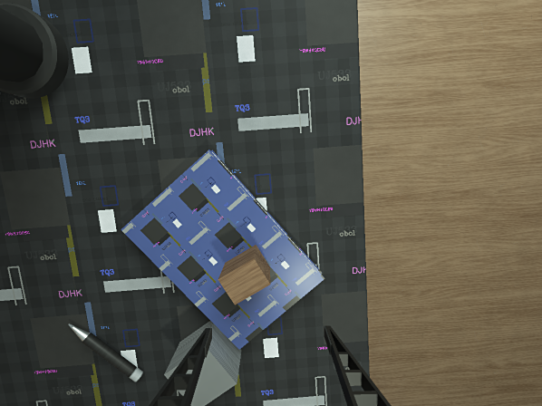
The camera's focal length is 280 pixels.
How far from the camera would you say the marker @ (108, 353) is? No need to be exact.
35 cm
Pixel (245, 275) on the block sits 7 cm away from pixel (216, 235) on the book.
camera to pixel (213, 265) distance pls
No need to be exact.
35 cm
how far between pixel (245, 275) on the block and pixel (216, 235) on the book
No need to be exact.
7 cm
